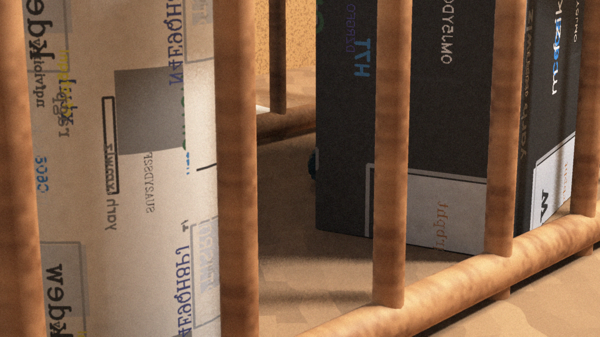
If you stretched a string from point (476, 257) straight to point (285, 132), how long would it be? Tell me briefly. Roughly 19.2 centimetres.
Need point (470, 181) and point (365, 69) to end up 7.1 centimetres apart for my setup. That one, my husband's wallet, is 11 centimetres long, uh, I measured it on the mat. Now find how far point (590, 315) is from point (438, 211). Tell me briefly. Around 5.8 centimetres.
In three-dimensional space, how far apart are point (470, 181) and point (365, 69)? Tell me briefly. Roughly 4.5 centimetres in a straight line.
